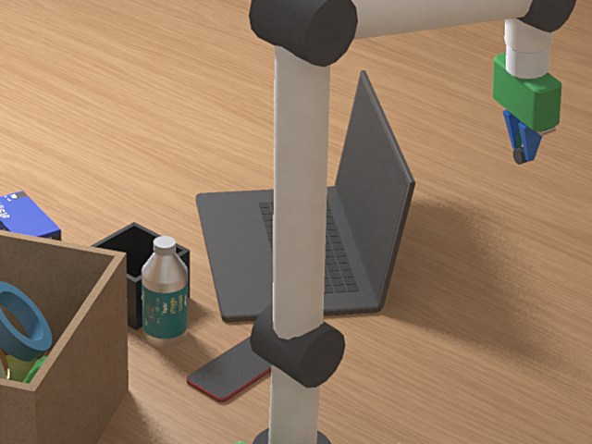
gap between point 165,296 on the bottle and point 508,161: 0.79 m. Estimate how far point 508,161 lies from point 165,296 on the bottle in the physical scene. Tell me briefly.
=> 0.79 m
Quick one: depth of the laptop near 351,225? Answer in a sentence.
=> The camera is 2.51 m from the laptop near 351,225.
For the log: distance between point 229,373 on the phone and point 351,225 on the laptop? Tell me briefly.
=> 0.41 m
